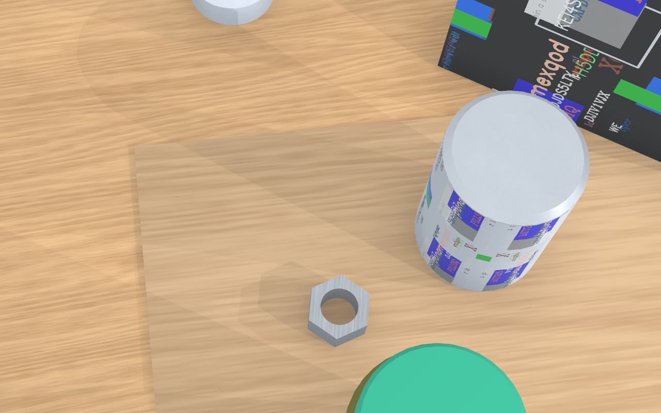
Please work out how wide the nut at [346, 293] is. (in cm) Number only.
3.2
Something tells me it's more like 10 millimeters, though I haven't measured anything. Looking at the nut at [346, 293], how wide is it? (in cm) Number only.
3.2
